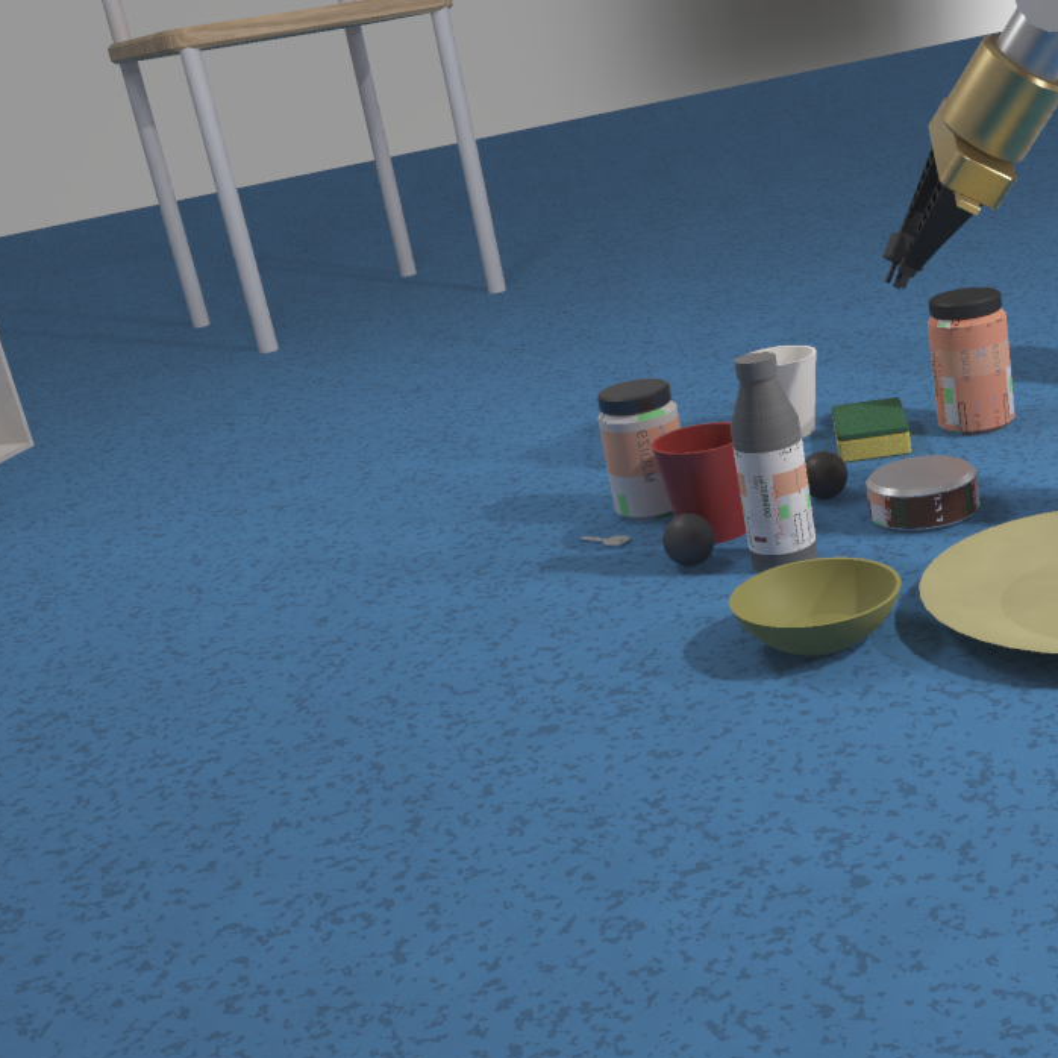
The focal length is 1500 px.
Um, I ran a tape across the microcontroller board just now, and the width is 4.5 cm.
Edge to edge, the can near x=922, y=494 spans 8.3 cm.
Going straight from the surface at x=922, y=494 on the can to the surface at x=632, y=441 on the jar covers 25 cm.
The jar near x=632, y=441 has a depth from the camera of 122.1 cm.
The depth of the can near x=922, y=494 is 111.6 cm.
